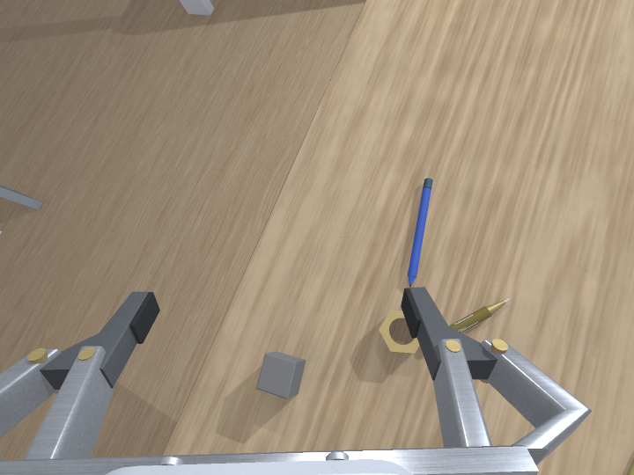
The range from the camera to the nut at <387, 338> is 0.305 m.
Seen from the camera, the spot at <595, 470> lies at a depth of 0.256 m.
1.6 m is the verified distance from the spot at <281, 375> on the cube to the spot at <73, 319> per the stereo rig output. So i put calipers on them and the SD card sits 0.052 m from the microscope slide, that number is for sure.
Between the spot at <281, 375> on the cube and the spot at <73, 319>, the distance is 1.6 m.
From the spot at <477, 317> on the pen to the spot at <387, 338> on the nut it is 0.082 m.
